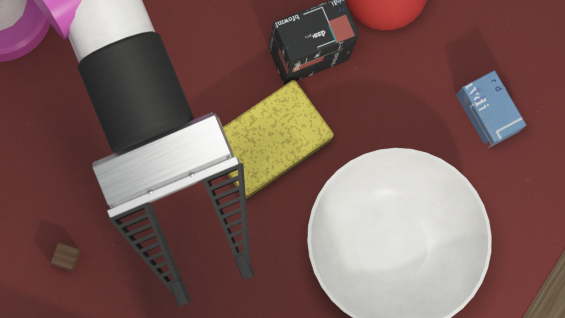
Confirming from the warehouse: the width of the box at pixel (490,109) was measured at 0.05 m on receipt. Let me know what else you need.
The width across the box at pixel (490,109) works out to 0.05 m.
